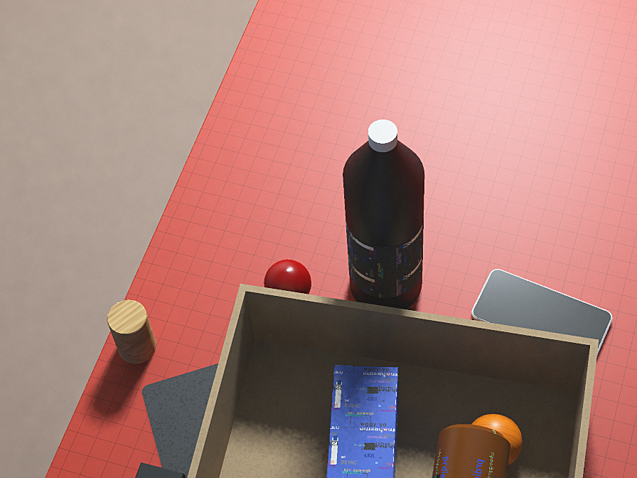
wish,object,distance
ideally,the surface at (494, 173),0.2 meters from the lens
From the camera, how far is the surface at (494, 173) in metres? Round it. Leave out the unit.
1.8

